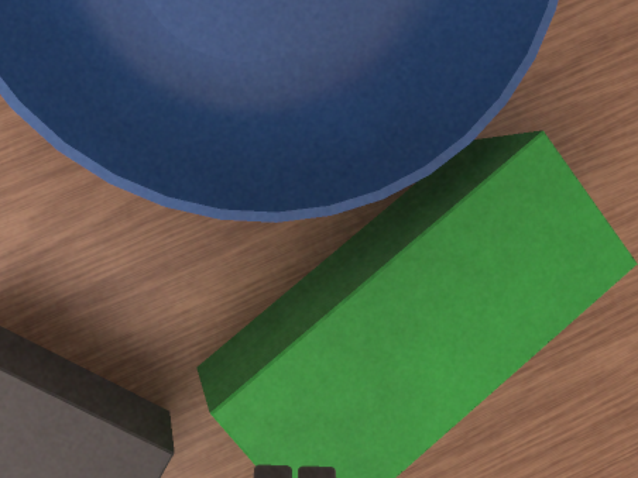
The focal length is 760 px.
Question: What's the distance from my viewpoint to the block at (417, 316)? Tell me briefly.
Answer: About 23.6 centimetres from the camera.

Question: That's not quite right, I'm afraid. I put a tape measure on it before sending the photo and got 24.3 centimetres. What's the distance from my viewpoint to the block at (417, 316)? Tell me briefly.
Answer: Using the given value, 24.3 centimetres.

